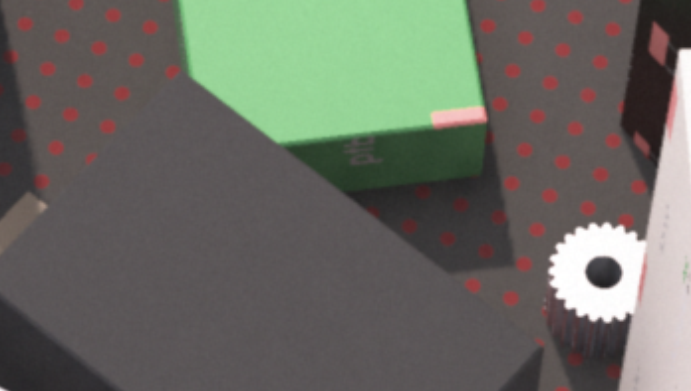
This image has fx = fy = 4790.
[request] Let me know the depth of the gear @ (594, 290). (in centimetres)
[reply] I'd say 115.3 centimetres.
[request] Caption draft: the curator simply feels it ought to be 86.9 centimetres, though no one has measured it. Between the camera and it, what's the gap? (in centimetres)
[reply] 115.3 centimetres or so.
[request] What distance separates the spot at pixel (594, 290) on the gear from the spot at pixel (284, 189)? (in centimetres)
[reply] Roughly 10.8 centimetres in a straight line.
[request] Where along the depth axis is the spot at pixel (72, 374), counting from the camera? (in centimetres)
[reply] 106.9 centimetres.
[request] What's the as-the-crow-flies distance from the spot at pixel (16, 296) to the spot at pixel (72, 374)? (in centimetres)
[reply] About 2.2 centimetres, straight-line.
